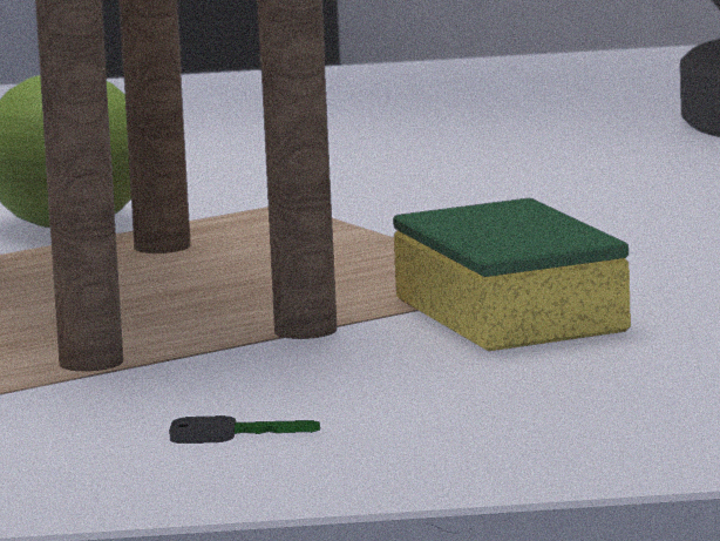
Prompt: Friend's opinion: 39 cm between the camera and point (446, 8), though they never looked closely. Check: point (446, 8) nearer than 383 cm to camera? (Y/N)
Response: N.

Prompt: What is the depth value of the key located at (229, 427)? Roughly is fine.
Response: Around 131 cm.

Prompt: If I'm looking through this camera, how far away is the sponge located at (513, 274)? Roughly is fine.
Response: Around 140 cm.

